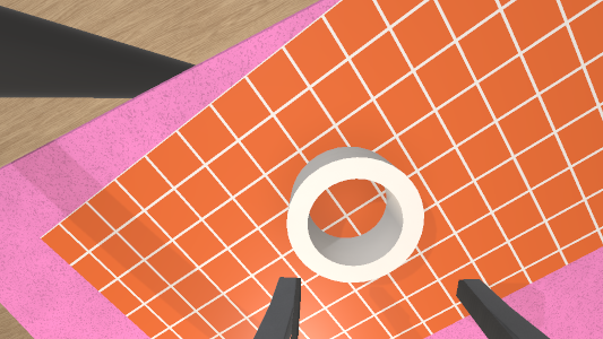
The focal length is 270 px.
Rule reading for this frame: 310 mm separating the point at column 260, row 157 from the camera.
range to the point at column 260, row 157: 310 mm
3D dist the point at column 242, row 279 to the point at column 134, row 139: 210 mm
